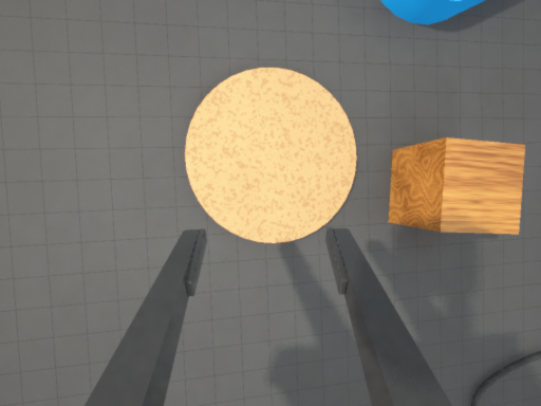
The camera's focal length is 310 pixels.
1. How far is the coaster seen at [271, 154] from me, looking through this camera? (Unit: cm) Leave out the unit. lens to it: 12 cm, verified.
12
